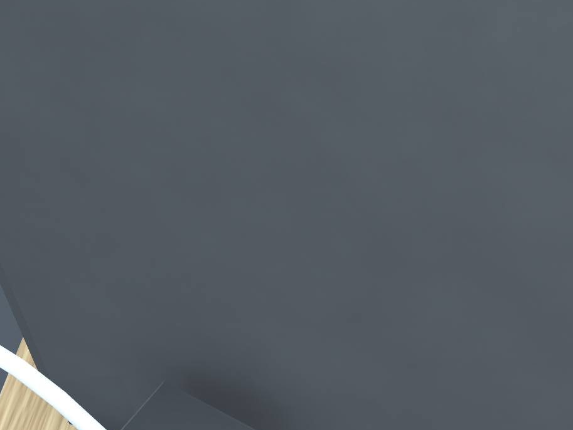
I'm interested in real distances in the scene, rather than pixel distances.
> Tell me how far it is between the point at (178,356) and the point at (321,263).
121 millimeters
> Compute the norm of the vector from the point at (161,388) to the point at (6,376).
154 millimeters
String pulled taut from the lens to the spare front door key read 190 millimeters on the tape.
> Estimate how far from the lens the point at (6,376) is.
769 millimeters
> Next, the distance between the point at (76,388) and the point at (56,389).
88 millimeters
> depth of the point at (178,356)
652 millimeters
